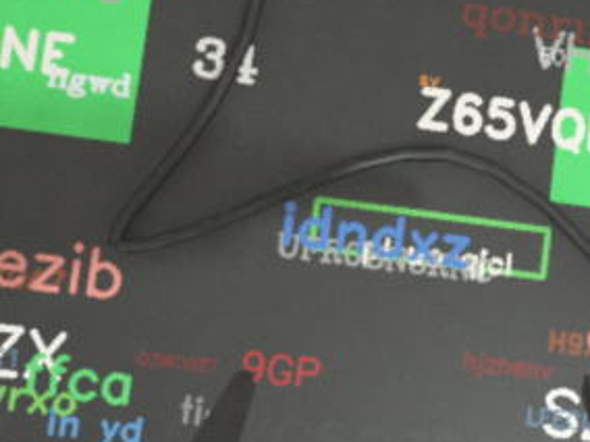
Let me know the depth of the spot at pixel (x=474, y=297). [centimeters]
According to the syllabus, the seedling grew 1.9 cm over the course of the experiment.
24.4 cm
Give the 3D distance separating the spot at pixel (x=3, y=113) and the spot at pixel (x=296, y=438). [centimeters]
16.7 cm
